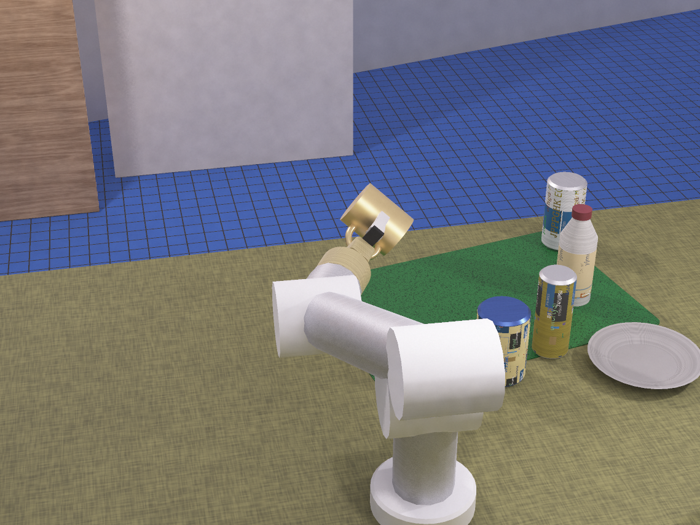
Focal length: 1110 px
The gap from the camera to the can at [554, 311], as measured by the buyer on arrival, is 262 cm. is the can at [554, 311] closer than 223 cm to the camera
No
